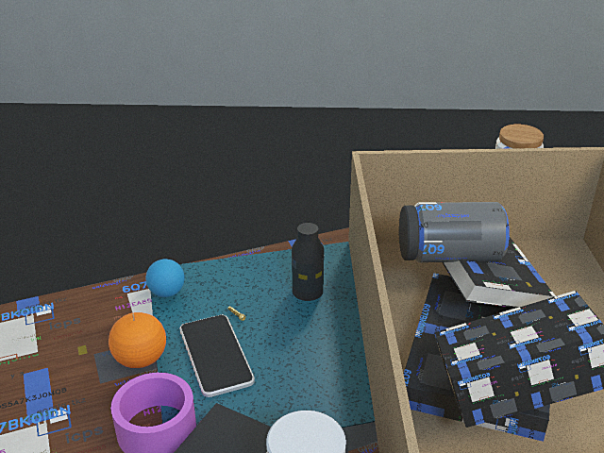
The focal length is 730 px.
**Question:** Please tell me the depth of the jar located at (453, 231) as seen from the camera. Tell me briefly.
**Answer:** 92 cm, roughly.

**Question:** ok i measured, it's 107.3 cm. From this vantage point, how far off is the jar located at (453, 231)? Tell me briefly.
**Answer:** Depth: 107.3 cm.

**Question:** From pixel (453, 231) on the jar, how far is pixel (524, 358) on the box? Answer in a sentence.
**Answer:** It comes to 23.9 cm.

